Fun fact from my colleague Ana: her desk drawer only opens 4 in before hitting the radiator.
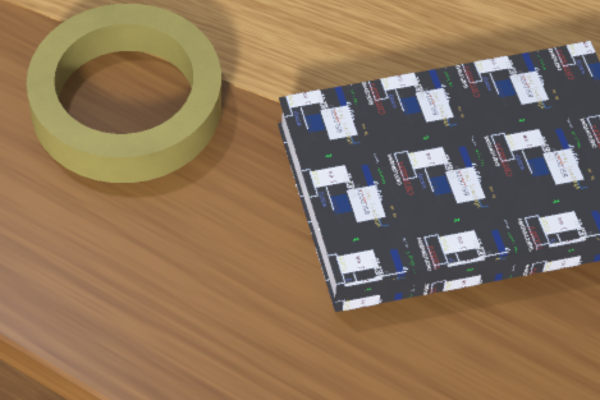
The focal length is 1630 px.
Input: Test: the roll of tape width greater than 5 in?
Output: nope
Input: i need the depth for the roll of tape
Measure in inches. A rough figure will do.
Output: Roughly 34 in from the viewpoint.
